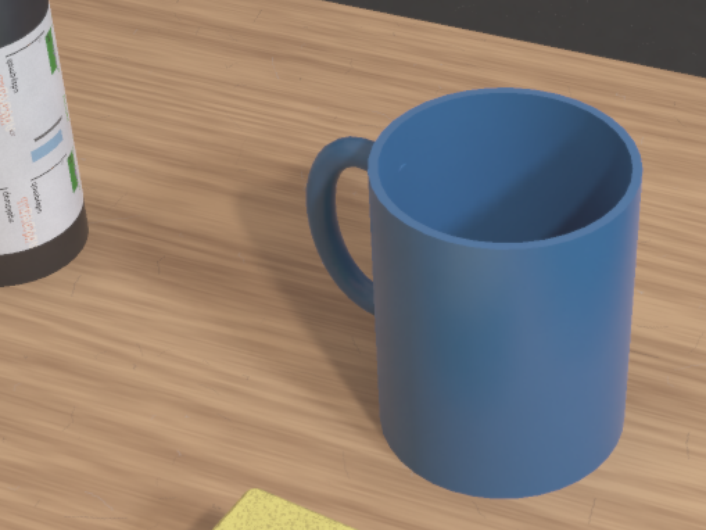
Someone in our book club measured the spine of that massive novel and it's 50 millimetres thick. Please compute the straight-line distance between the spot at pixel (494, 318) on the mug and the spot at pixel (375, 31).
296 millimetres.
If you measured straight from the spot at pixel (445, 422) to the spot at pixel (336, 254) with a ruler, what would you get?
81 millimetres.
